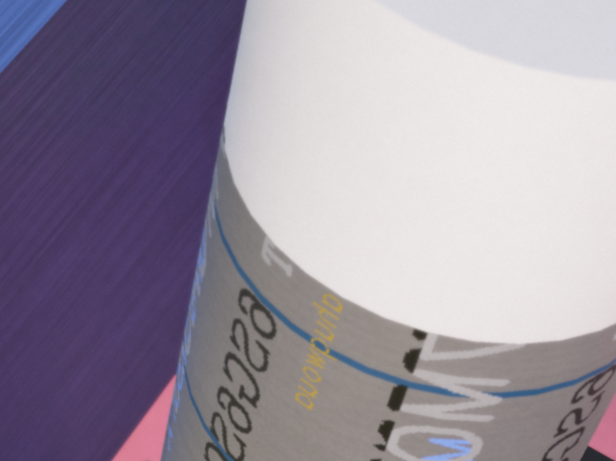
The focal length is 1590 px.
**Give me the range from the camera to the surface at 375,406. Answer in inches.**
Estimated at 7.5 inches.

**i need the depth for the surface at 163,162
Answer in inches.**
Depth: 21.2 inches.

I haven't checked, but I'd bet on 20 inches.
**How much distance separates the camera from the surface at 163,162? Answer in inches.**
That's 21.2 inches.

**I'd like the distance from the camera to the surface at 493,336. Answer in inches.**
It's about 7.1 inches away.

